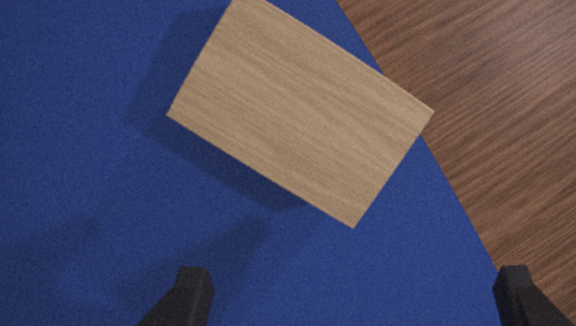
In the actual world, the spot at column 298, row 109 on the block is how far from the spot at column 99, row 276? About 173 mm
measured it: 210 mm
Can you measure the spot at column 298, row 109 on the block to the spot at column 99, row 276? 210 mm
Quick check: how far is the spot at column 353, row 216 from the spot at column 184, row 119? About 96 mm
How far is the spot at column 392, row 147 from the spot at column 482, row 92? About 93 mm
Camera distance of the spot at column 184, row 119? About 206 mm
